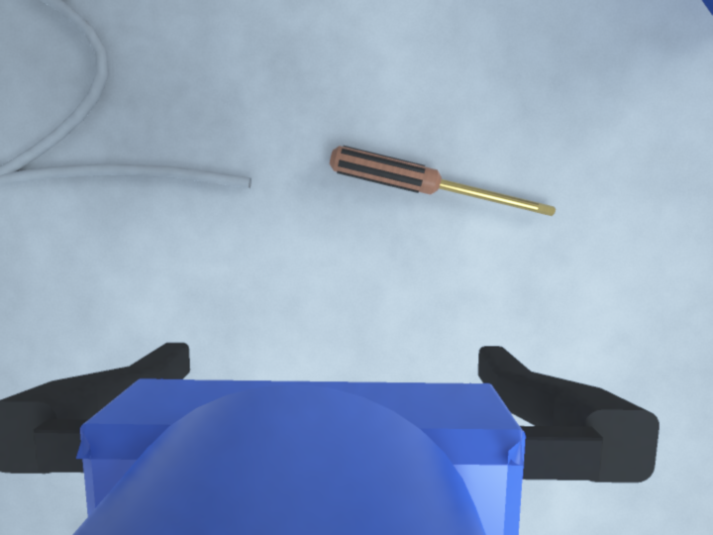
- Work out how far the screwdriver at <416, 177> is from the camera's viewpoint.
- 25 centimetres.
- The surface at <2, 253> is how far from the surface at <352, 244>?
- 20 centimetres.
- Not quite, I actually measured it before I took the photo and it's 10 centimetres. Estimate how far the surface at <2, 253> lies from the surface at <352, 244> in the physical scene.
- 10 centimetres.
